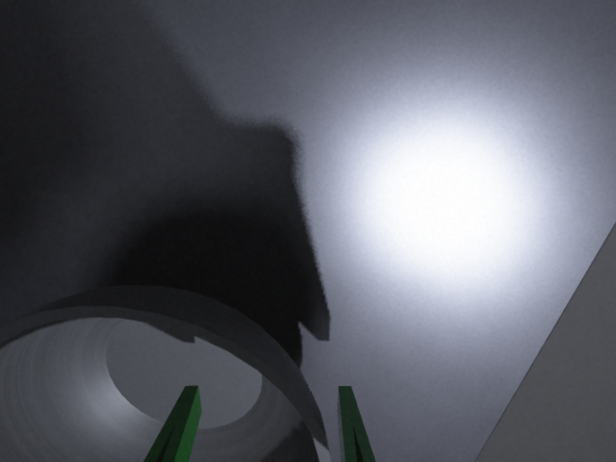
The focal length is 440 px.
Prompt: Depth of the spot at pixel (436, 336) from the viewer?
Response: 135 mm

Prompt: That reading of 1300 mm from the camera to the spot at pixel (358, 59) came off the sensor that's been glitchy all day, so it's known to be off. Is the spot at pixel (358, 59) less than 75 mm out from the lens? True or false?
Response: False

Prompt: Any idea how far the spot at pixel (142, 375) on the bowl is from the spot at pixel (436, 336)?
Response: 97 mm

